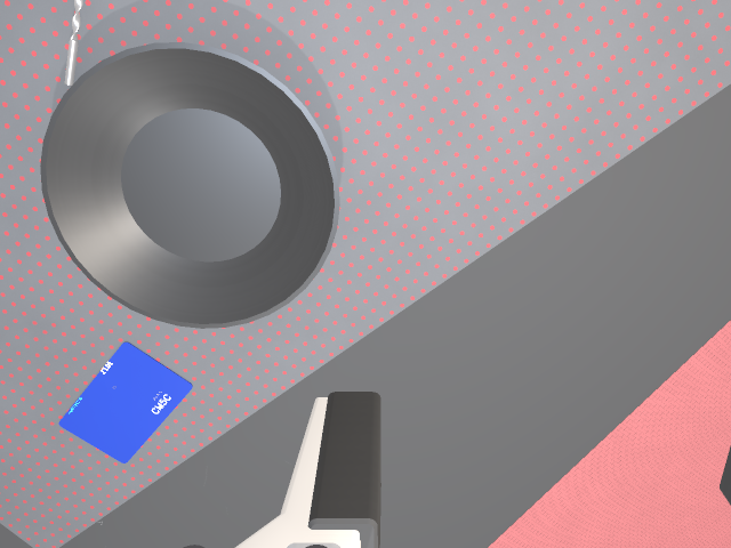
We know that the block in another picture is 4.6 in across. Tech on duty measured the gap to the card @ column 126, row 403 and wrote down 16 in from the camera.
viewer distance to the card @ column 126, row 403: 16 in.
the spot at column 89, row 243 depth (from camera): 13.7 in.
